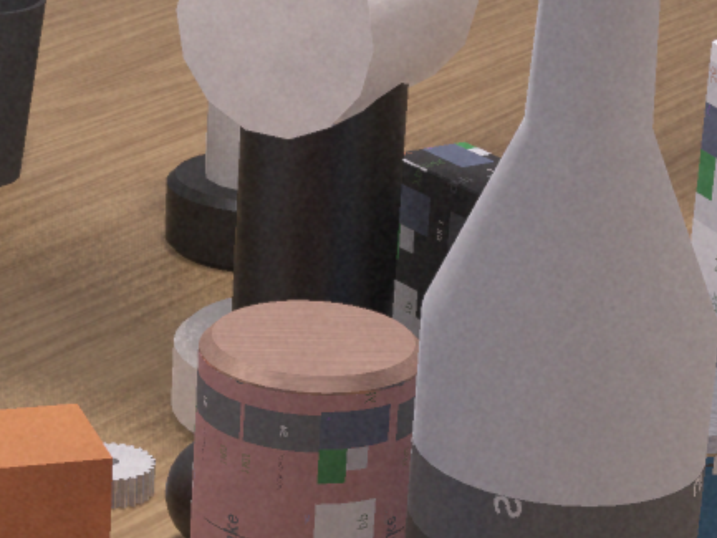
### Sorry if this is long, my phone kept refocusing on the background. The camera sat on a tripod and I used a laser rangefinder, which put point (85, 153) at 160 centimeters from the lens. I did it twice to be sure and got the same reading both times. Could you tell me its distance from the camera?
160 centimeters

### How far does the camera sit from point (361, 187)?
118.2 centimeters

